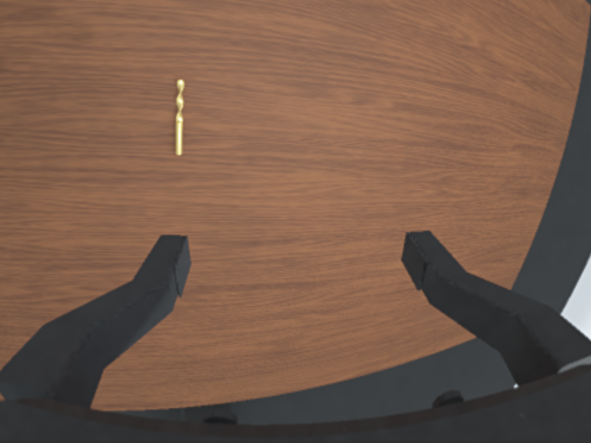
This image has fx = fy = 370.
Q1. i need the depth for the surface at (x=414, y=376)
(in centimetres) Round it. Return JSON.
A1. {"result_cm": 258}

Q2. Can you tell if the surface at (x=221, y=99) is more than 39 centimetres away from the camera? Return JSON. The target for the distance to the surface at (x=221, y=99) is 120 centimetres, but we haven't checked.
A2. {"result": false}

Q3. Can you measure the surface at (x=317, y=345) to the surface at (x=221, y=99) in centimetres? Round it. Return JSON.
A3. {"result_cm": 37}

